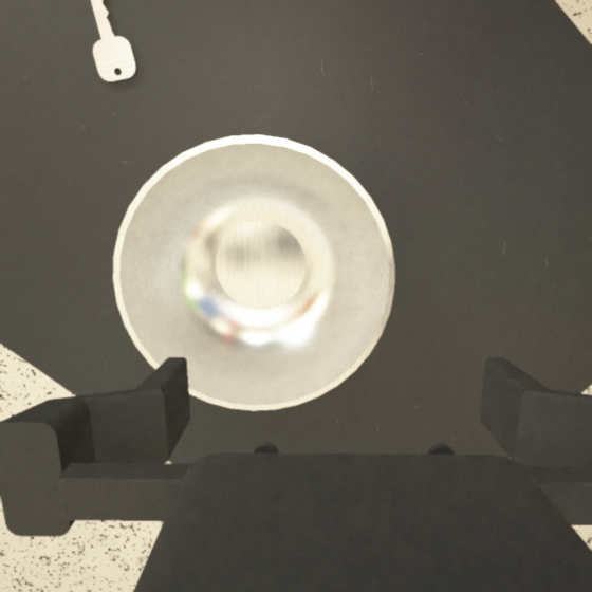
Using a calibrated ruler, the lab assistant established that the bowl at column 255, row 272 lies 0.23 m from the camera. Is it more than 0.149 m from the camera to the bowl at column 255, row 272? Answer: Yes.
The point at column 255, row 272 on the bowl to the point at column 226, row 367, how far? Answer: 0.053 m.
